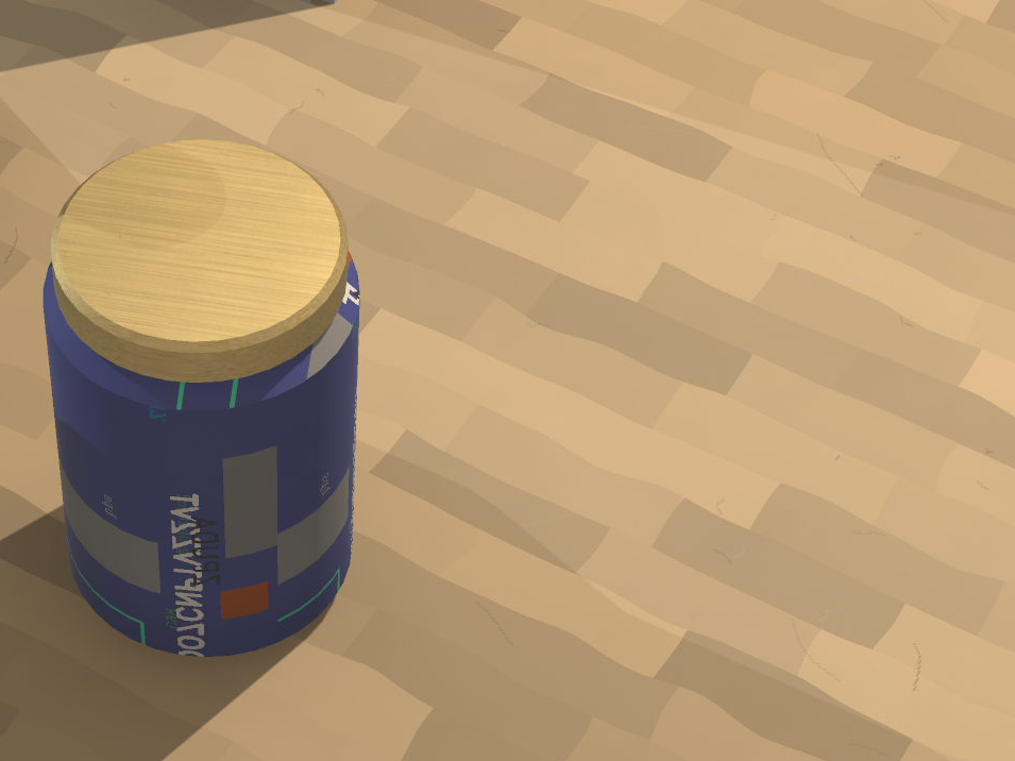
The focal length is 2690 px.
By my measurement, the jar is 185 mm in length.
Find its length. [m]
0.185 m
